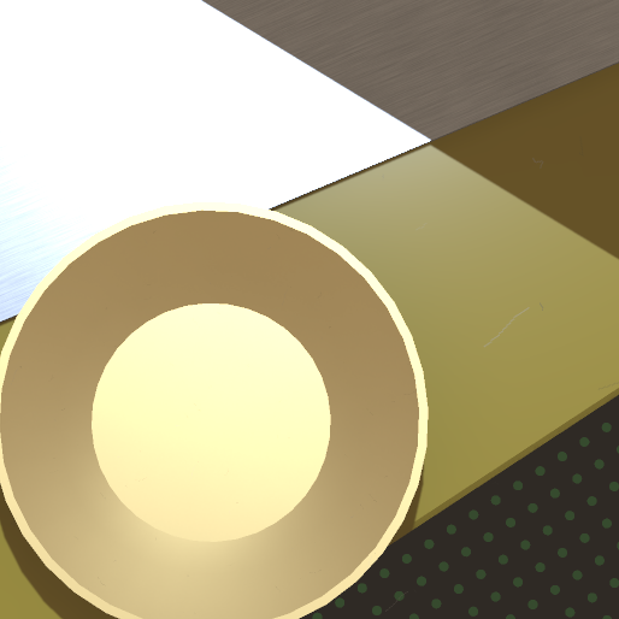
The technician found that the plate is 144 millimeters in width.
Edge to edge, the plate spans 144 millimeters.
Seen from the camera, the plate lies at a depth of 841 millimeters.
